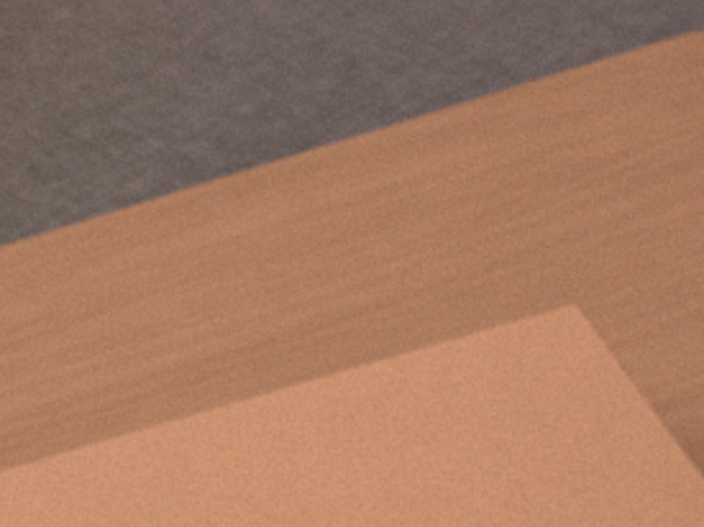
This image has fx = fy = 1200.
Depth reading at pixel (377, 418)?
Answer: roughly 8.6 inches
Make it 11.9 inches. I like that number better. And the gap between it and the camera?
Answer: roughly 8.6 inches
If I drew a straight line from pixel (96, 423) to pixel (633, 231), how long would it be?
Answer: roughly 6.8 inches
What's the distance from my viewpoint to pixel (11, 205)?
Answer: roughly 17.2 inches
